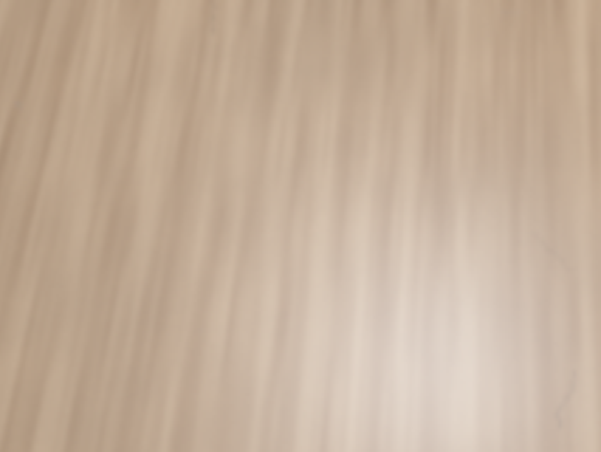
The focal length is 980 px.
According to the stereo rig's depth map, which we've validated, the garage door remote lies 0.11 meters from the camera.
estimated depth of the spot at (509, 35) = 0.2 meters.
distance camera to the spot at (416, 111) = 0.2 meters.
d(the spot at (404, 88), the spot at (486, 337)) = 0.06 meters.
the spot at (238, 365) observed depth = 0.18 meters.
